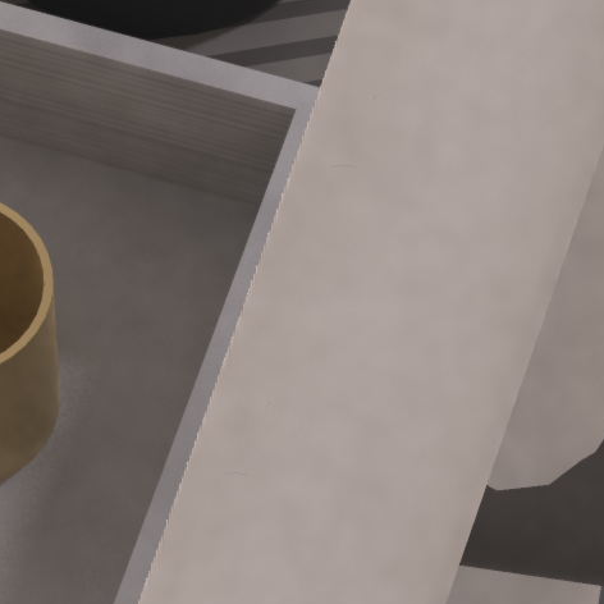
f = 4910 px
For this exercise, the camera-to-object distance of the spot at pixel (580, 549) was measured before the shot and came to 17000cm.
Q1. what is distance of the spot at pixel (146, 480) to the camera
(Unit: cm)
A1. 166.7cm

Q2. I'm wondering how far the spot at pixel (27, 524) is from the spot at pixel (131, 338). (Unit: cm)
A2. 8cm

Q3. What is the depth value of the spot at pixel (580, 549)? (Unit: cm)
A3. About 149.1cm, going by the photo. Is 17000cm a typo?

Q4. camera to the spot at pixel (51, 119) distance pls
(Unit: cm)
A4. 171.2cm

